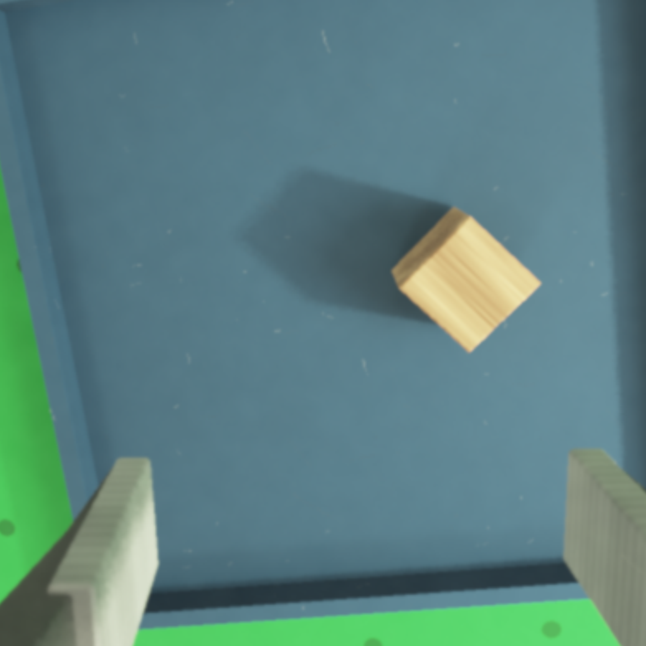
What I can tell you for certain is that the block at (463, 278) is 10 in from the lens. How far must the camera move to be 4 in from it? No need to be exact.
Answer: 6 in.
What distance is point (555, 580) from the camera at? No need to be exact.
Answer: 12 in.
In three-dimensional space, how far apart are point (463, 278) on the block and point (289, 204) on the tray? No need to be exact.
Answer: 3 in.
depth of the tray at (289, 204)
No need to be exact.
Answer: 11 in.
